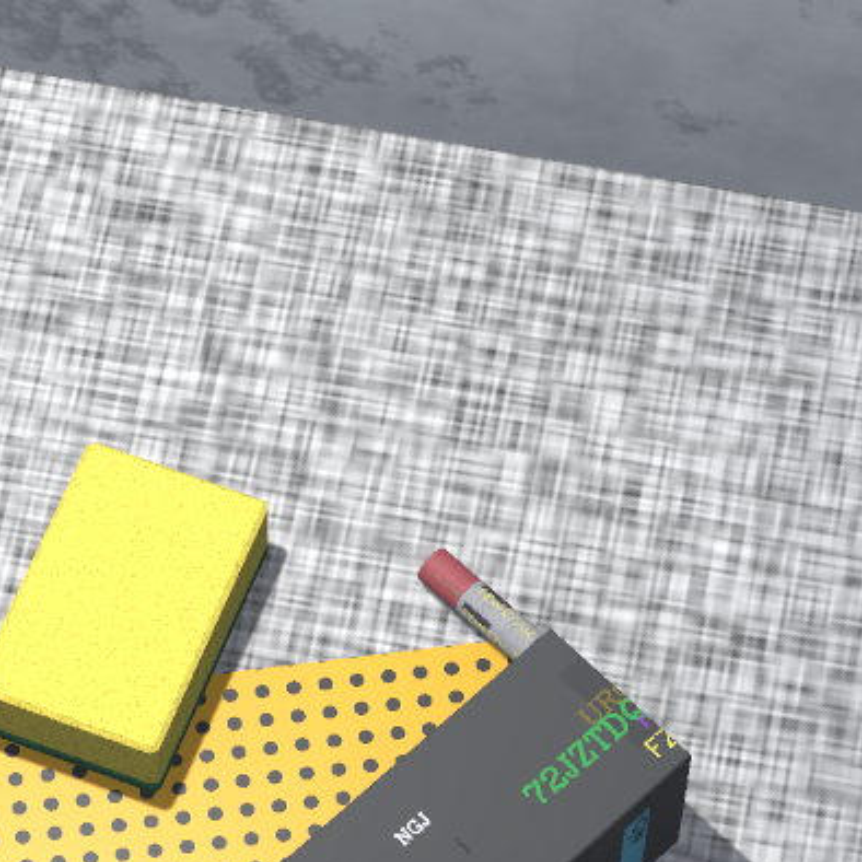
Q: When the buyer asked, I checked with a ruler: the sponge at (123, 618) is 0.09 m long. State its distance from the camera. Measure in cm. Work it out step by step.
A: Real size ≈ 9.0 cm (given)
Edge pixels: (57, 758), (185, 474)
Apparent size = √((185 - 57)² + (758 - 474)²) = 312 px
Focal length ≈ 5120 px
Depth = focal length · real size / apparent size = 5120 · 9.0 / 312 = 147.7 cm
